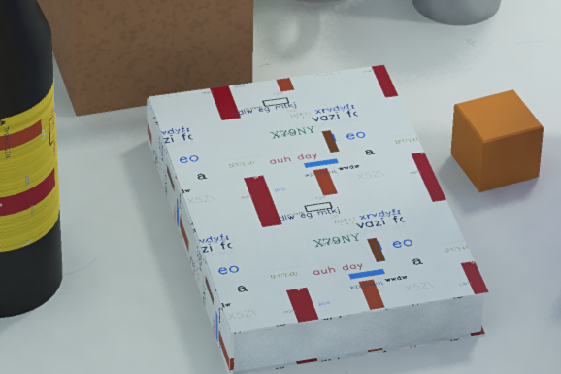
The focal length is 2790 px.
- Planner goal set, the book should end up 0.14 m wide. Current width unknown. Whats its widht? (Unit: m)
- 0.13 m
